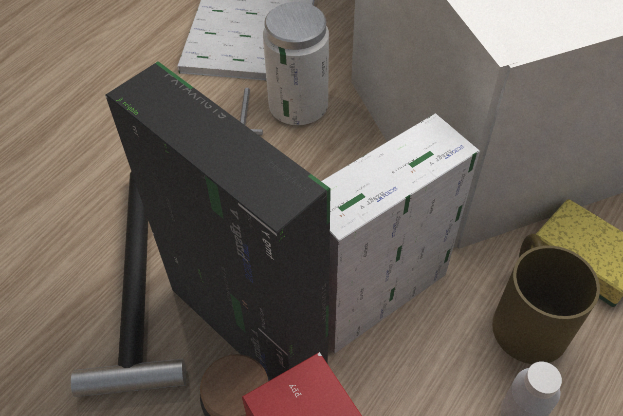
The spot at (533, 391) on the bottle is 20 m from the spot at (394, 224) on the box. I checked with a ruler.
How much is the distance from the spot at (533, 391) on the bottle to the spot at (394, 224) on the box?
20 m can't be right. It looks like about 19.7 centimetres.
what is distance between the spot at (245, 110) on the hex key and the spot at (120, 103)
Just about 41.3 centimetres.
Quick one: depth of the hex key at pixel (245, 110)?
The depth is 93.6 centimetres.
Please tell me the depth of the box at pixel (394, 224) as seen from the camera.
Somewhere near 60.8 centimetres.
